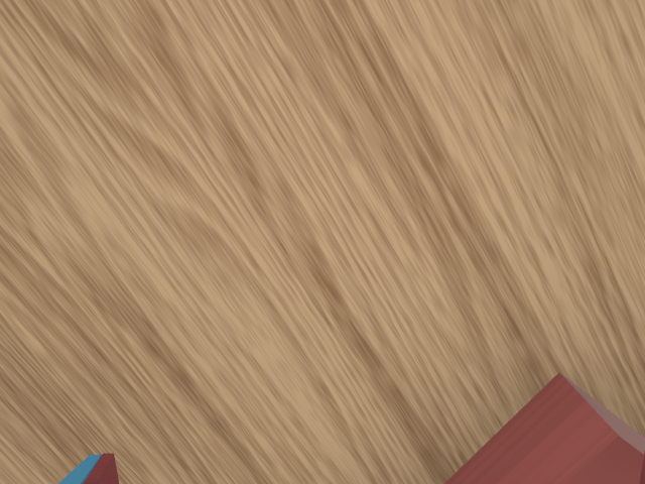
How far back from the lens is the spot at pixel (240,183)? Looks like 10.7 cm.
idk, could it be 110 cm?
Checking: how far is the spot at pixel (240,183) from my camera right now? Somewhere near 10.7 cm.
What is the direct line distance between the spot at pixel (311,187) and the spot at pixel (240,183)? My estimate is 1.7 cm.
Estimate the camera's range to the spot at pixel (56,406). 12.4 cm or so.
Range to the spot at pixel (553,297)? Around 11.6 cm.
